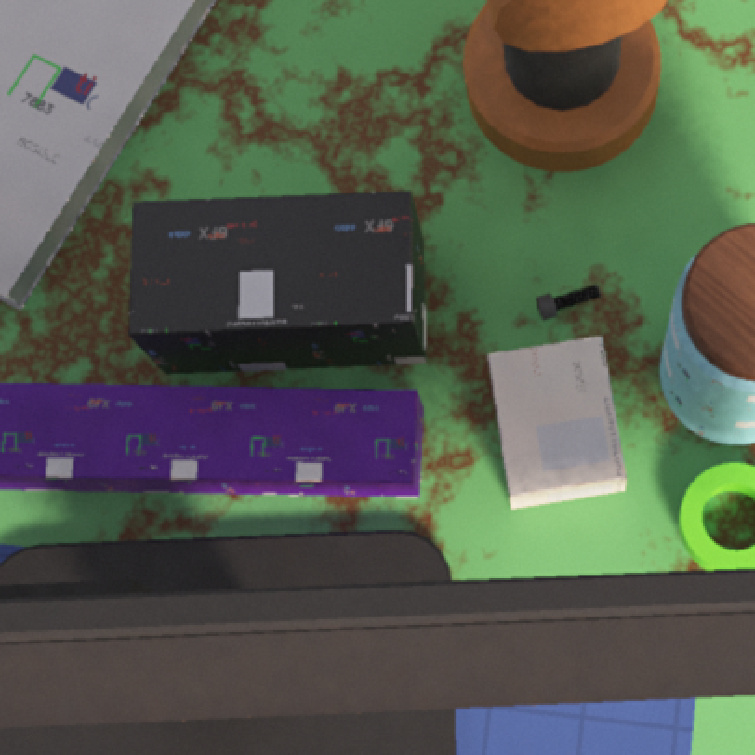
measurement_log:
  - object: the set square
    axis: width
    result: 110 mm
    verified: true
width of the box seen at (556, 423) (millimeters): 54
